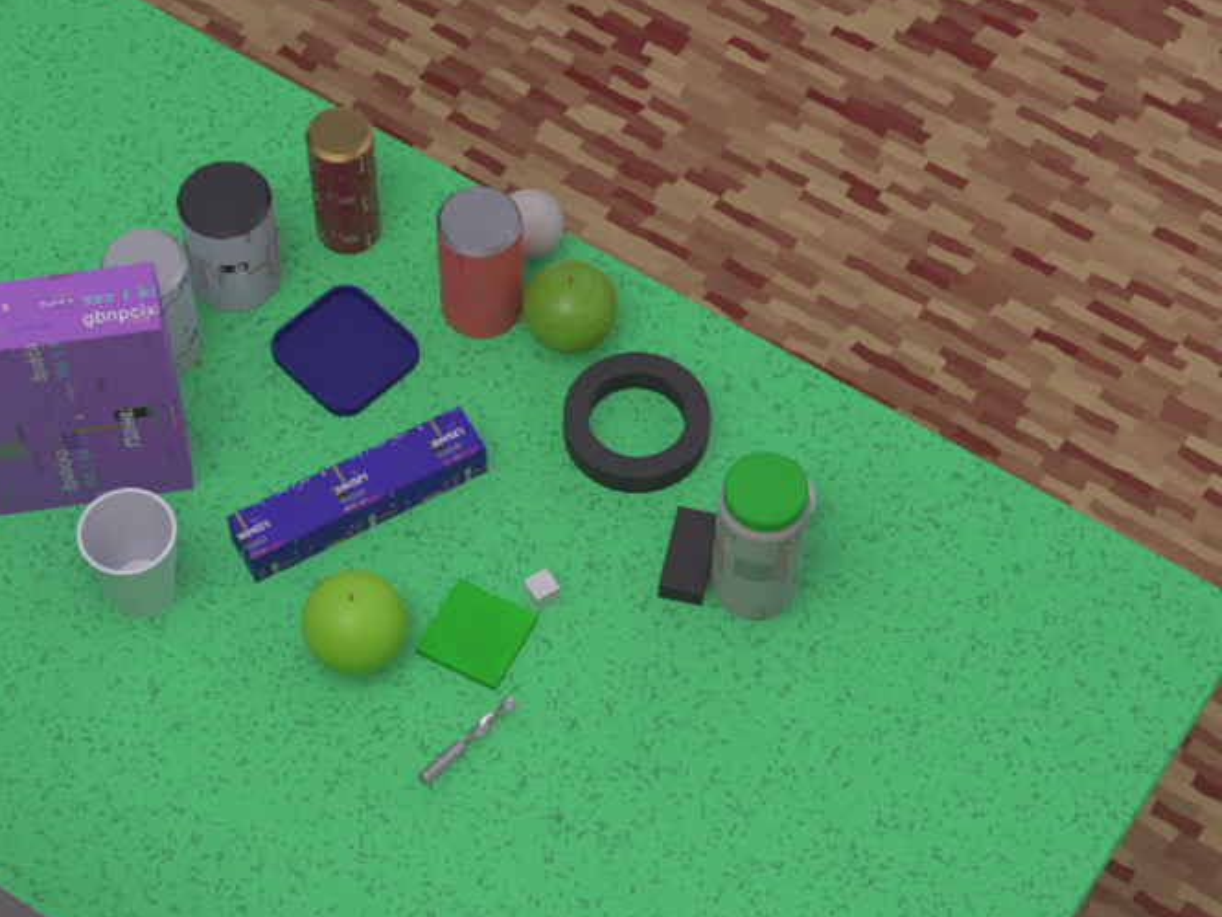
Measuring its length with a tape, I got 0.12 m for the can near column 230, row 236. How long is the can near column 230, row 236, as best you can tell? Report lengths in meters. 0.12 m.
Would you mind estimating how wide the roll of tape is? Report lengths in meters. 0.11 m.
